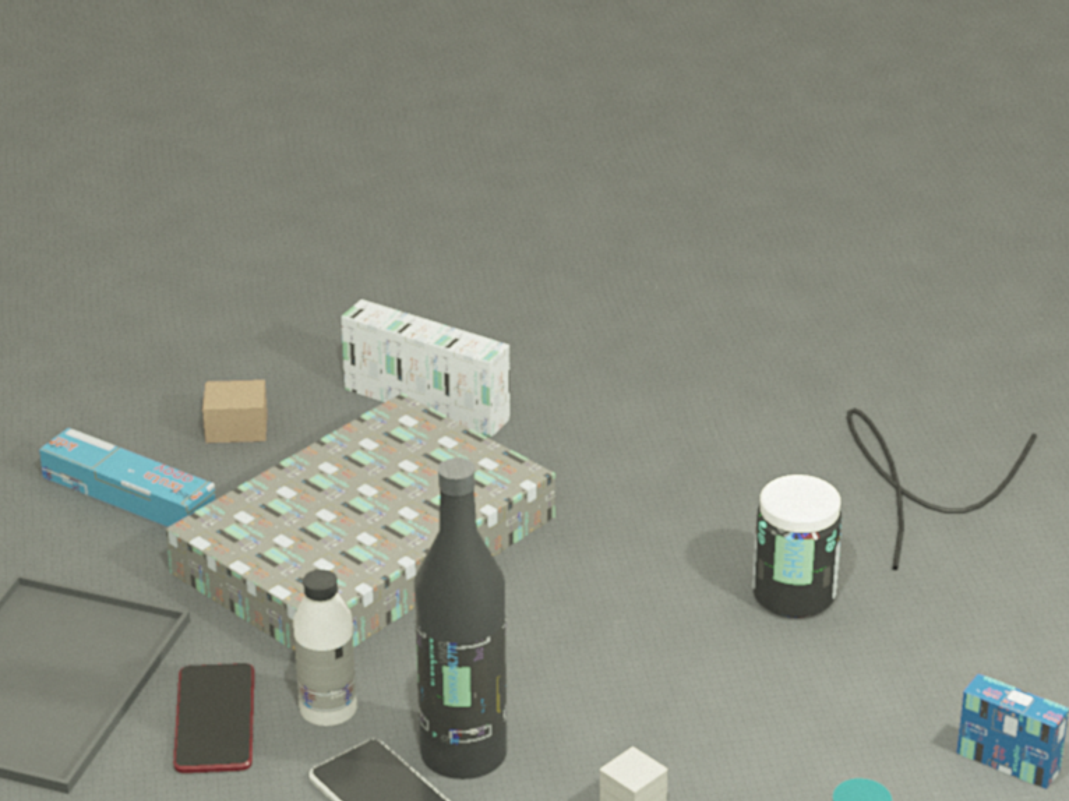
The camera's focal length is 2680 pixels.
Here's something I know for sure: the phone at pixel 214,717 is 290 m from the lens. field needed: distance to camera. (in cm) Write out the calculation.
290 m can't be right, so I'll go by the picture.
Physical span ≈ 6.8 cm
Opposite edges: (176, 717), (252, 719)
Span in pixels = √((252 − 176)² + (719 − 717)²) = 76 px
Depth = focal length × physical span / span in pixels = 2680 × 6.8 / 76 = 239.8 cm
